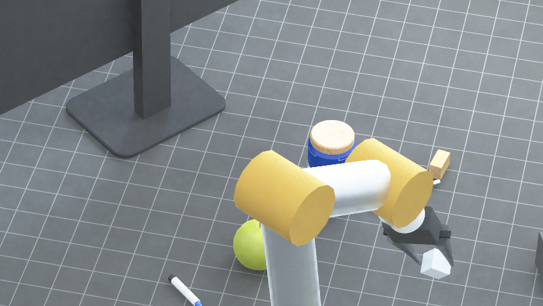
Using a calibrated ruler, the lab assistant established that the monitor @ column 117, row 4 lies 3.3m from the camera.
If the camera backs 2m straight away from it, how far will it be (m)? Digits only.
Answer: 5.3
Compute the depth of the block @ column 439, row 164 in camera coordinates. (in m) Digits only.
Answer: 3.36
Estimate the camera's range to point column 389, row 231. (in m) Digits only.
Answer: 2.96
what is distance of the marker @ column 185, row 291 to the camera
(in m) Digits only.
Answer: 3.18
